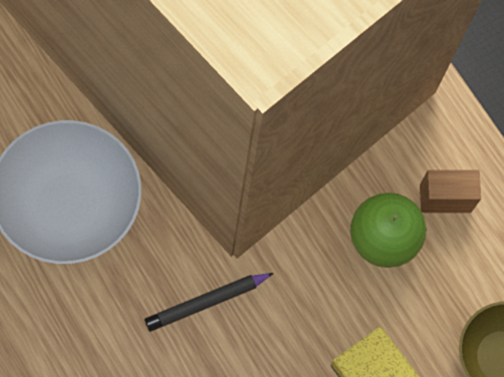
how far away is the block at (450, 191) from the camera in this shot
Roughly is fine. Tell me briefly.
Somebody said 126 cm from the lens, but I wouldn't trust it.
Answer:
About 134 cm from the camera.
